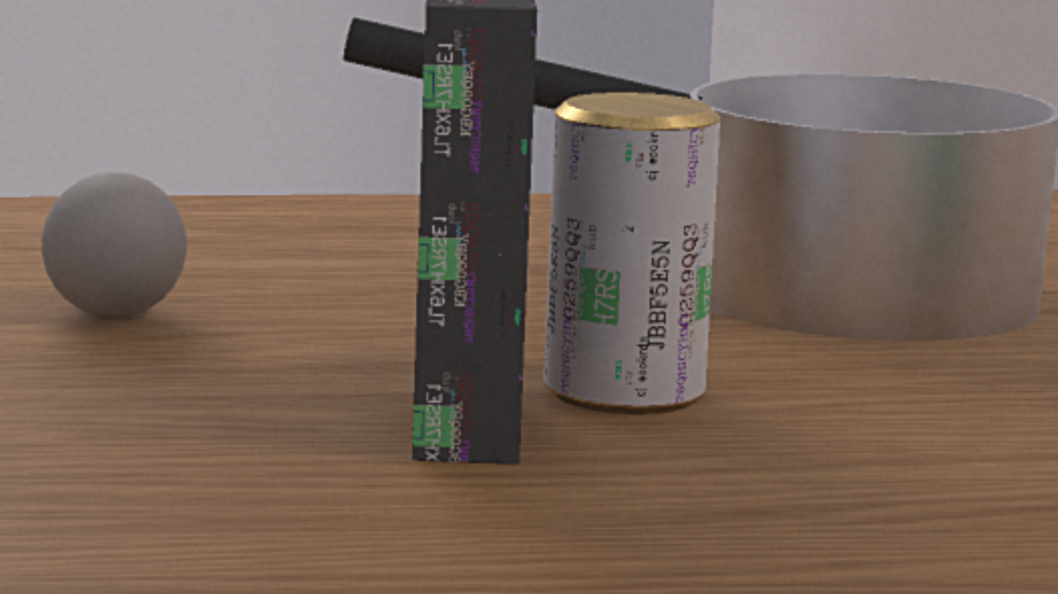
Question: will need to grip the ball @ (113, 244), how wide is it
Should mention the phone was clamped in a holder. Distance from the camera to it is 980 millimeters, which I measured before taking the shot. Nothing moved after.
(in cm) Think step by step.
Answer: Depth ≈ 98.0 cm (from the question)
Endpoints: (43, 244), (186, 244)
Size in the image = 186 − 43 = 143 px
Focal length ≈ 2660 px
True size = depth × size in the image ÷ focal length = 98.0 × 143 ÷ 2660 = 5.3 cm
